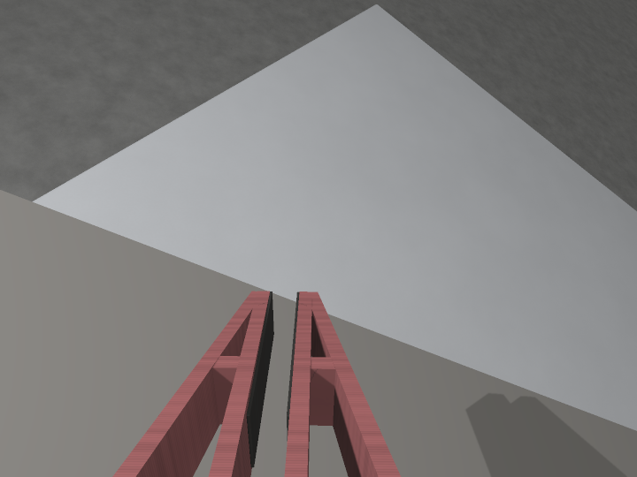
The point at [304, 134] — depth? Somewhere near 10.4 in.
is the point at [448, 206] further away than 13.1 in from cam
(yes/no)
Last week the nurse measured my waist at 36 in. no
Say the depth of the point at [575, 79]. The point at [575, 79] sits about 81.3 in away.
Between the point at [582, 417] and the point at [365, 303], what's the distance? ~5.6 in
